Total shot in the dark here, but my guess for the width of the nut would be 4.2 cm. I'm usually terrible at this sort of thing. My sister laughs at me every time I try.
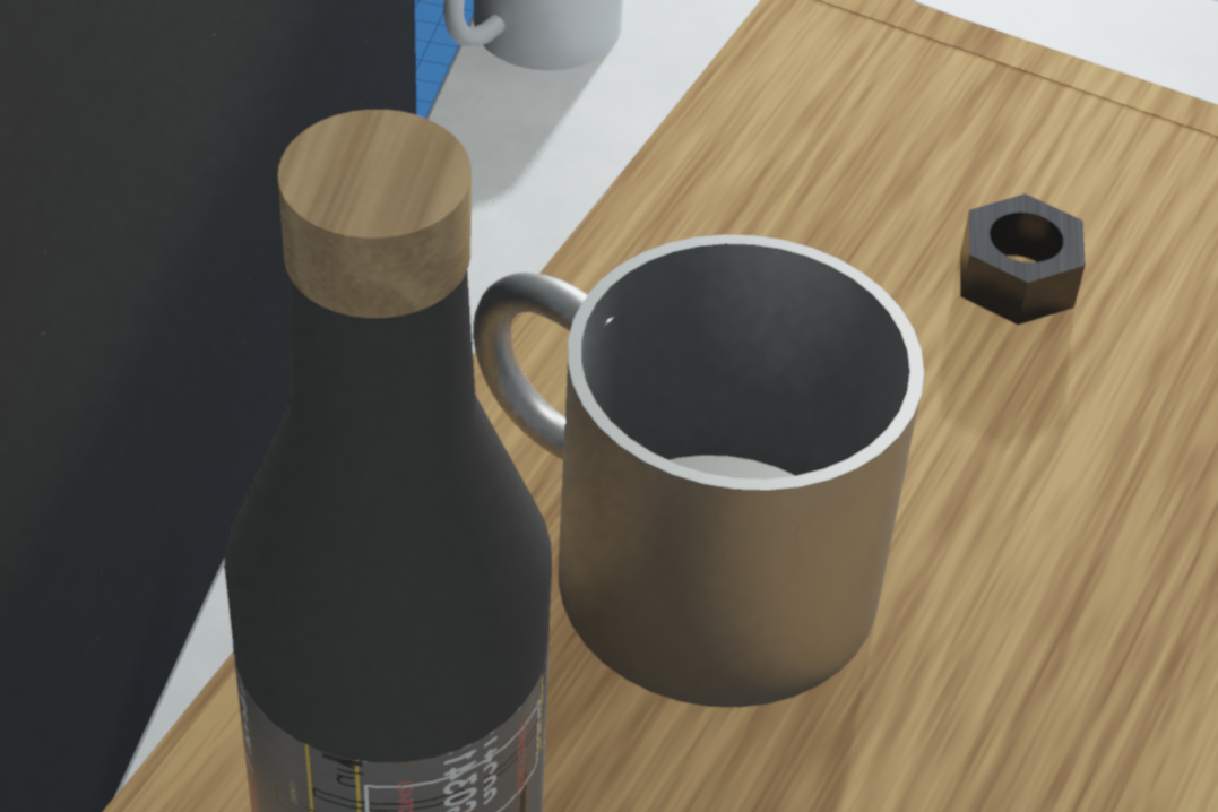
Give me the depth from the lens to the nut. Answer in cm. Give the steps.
True size ≈ 3.4 cm
Edge pixels: (962, 246), (1082, 272)
Size in the image = √((1082 − 962)² + (272 − 246)²) = 123 px
Focal length ≈ 2430 px
Depth = focal length × true size / size in the image = 2430 × 3.4 / 123 = 67.2 cm
